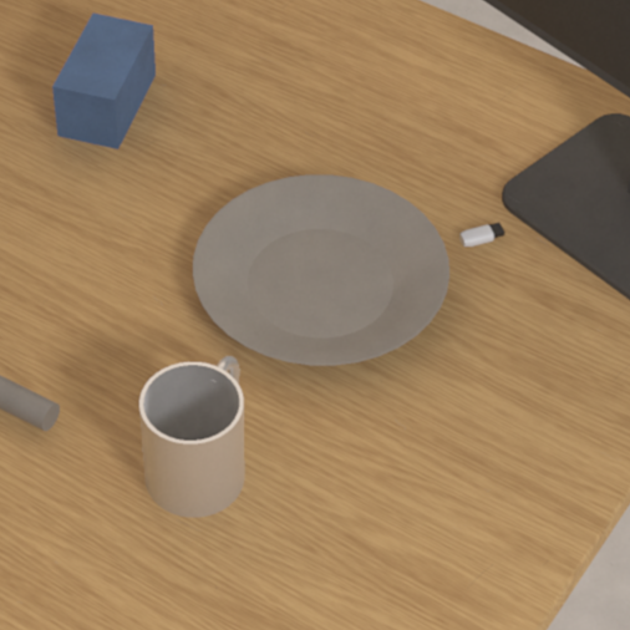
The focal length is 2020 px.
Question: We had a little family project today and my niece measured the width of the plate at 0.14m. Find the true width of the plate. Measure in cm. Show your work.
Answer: Physical size = 14.0 cm (your figure)
So the width is 14.0 cm.
